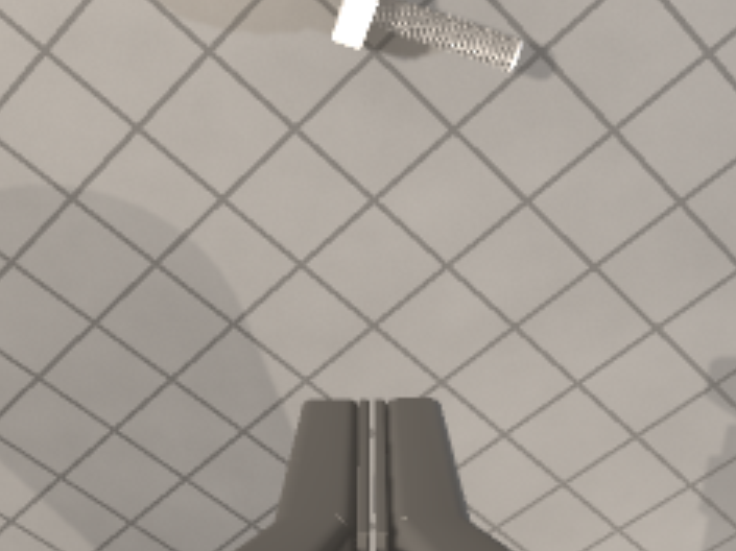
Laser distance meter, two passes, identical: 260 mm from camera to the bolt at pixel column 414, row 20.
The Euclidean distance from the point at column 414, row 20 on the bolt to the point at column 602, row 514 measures 237 mm.
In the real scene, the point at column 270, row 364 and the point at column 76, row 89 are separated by 127 mm, point to point.
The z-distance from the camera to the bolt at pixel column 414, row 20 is 260 mm.
